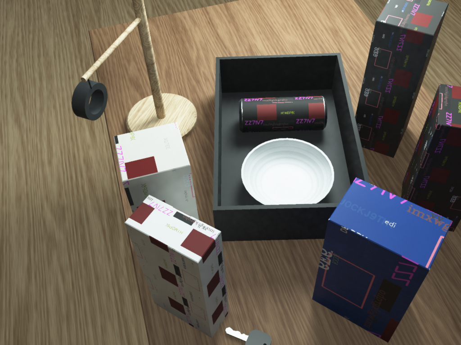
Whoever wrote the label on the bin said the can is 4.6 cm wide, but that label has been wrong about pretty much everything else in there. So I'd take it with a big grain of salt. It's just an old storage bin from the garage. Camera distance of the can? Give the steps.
True size ≈ 5.1 cm
Endpoints: (282, 97), (283, 130)
Apparent size = √((283 − 282)² + (130 − 97)²) = 33 px
Focal length ≈ 500 px
Distance = focal length × true size / apparent size = 500 × 5.1 / 33 = 77.3 cm
